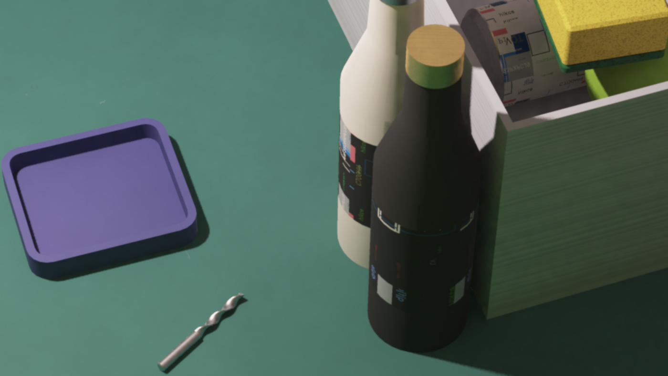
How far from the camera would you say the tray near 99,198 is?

1.329 meters

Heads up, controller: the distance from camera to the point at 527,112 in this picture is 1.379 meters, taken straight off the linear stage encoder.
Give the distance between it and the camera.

1.379 meters

